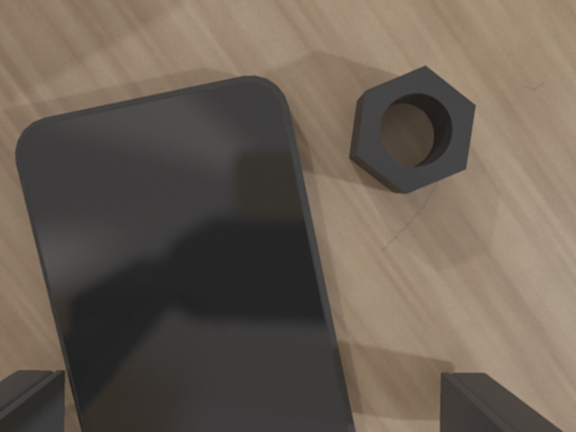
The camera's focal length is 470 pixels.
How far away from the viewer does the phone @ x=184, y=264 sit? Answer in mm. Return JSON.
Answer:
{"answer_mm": 115}
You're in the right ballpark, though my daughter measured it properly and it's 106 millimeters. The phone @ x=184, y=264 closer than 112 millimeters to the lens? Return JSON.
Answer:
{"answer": true}
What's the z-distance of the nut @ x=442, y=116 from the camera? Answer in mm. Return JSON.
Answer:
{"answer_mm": 103}
